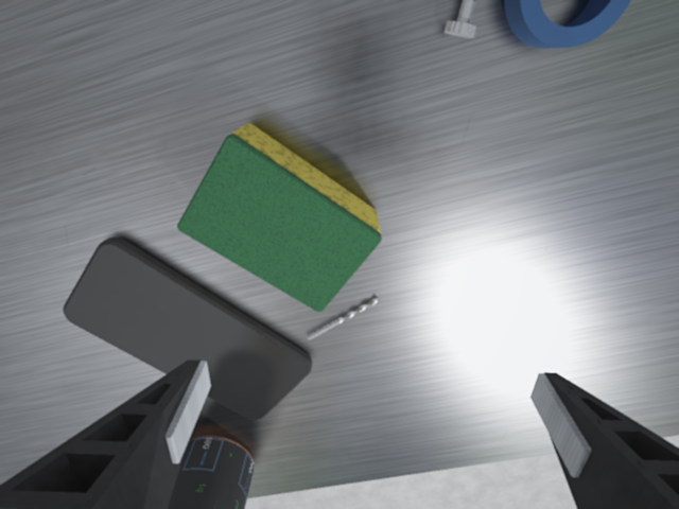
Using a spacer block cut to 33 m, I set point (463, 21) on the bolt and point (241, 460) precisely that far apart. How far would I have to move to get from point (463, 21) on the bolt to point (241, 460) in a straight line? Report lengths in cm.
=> I think there's been a mix-up: it looks like 33 cm, not 33 m.
